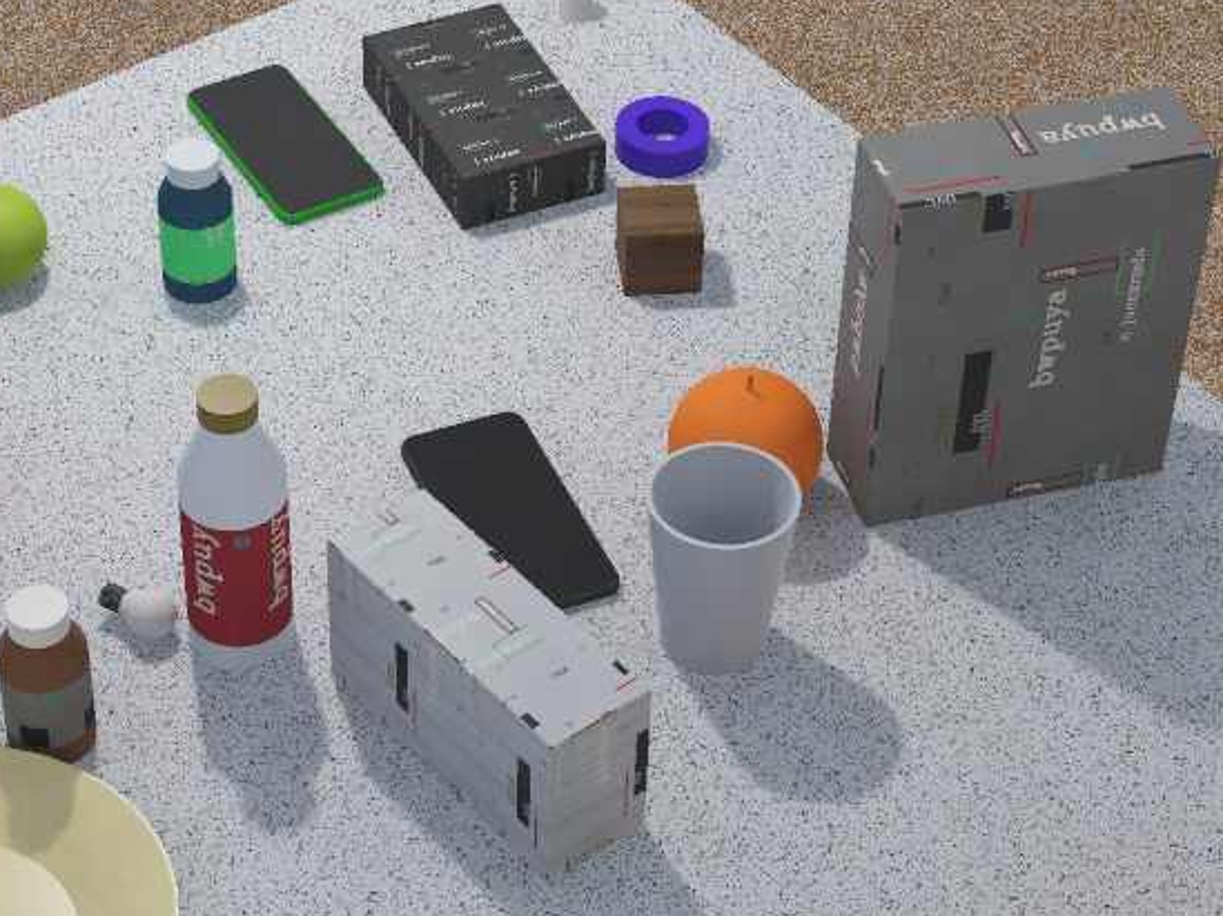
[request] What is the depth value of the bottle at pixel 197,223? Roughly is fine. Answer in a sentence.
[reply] The camera is separated from the bottle at pixel 197,223 by 1.9 meters.
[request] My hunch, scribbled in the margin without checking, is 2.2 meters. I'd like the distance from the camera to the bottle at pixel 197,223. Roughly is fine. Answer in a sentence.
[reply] Relative to the camera, the bottle at pixel 197,223 sits at a depth of 1.9 meters.
